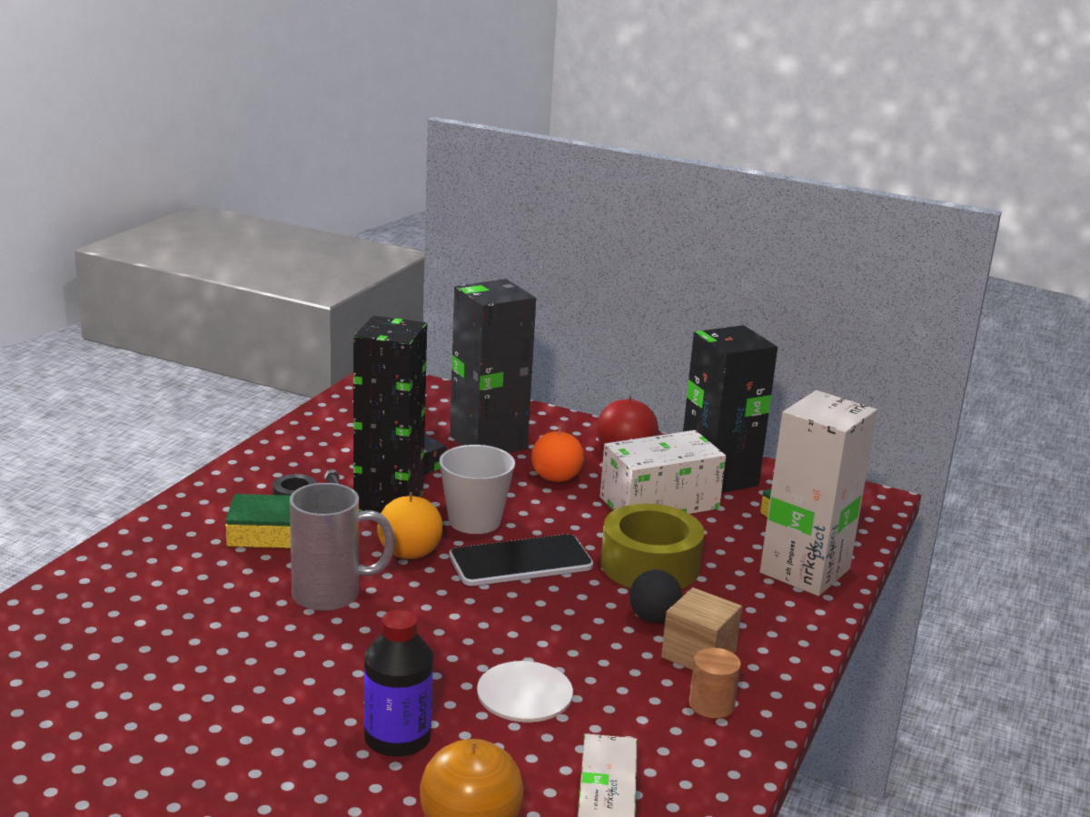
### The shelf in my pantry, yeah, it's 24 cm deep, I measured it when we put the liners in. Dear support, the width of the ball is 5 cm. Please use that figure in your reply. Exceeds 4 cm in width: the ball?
Yes.

